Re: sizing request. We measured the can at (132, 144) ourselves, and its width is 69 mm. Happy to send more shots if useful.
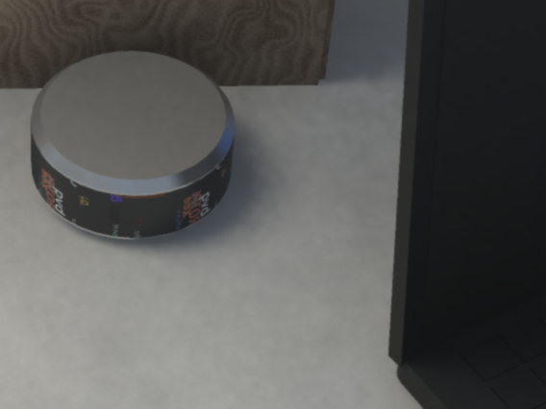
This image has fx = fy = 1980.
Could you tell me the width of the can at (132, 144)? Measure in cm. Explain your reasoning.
True size ≈ 6.9 cm (as stated)
Answer: 6.9 cm
